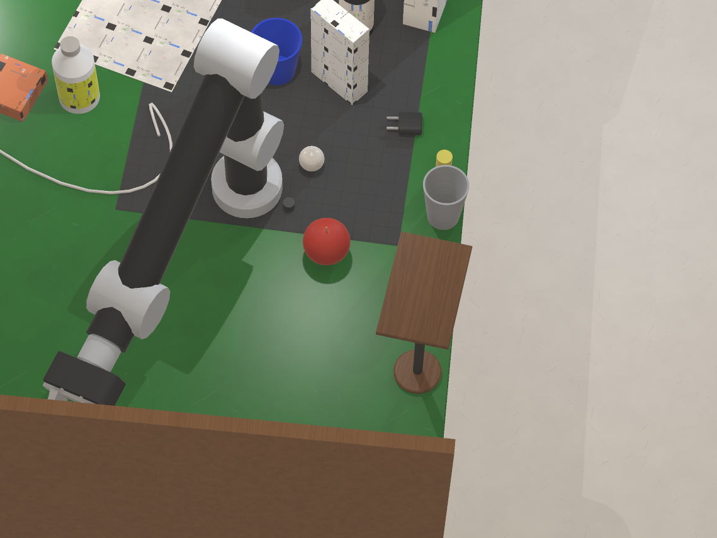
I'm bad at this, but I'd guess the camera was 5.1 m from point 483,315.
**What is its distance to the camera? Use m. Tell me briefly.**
Its depth is about 4.1 m.

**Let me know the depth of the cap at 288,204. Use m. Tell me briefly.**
Looks like 3.35 m.

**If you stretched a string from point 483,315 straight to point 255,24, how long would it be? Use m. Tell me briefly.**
Looks like 0.85 m.

